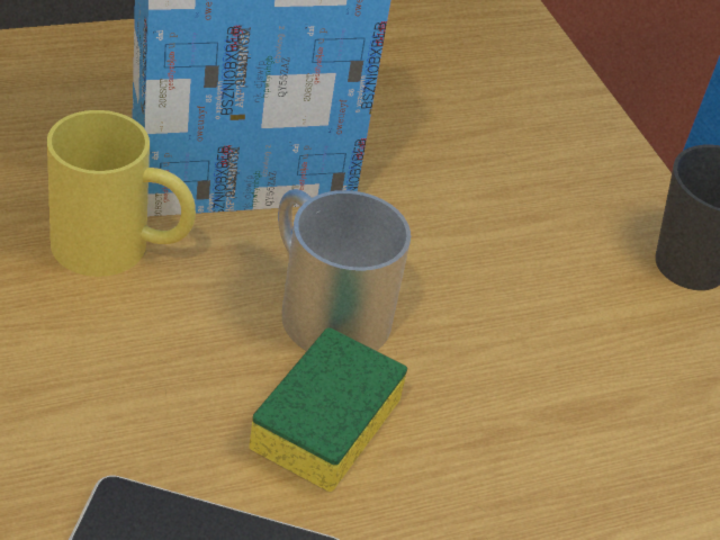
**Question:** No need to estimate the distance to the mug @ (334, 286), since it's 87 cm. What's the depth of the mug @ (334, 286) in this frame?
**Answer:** 87 cm

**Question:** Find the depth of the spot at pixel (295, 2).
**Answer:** 89.3 cm

